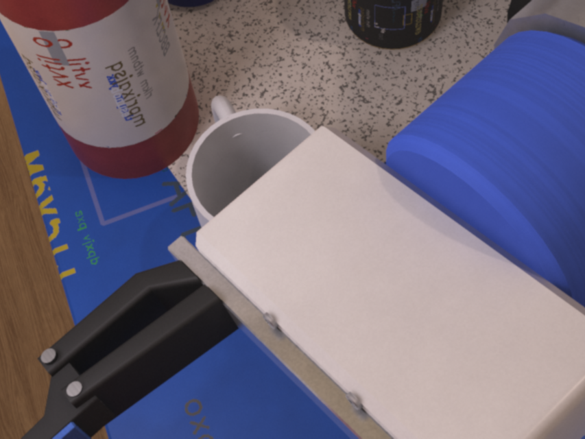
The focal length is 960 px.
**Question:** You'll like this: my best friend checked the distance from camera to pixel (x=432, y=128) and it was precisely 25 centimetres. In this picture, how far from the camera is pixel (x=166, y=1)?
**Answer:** 53.3 centimetres

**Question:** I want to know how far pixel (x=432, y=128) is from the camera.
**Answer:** 25 centimetres

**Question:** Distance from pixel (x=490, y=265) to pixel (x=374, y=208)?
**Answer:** 3.7 centimetres

